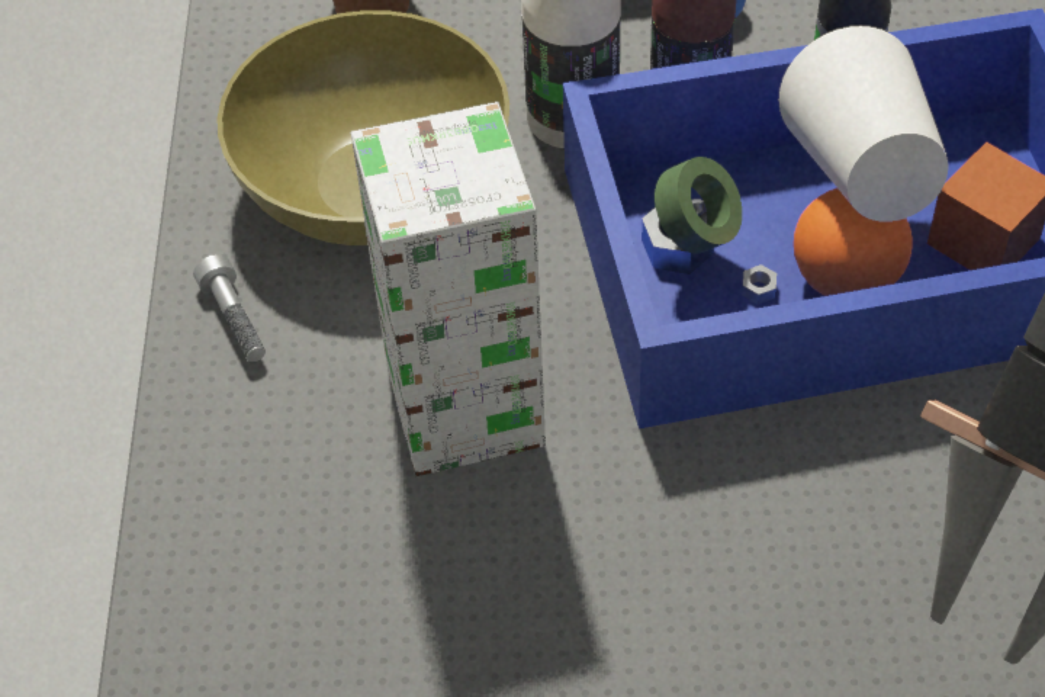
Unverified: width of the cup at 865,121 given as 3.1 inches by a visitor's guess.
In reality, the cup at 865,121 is 2.8 inches wide.
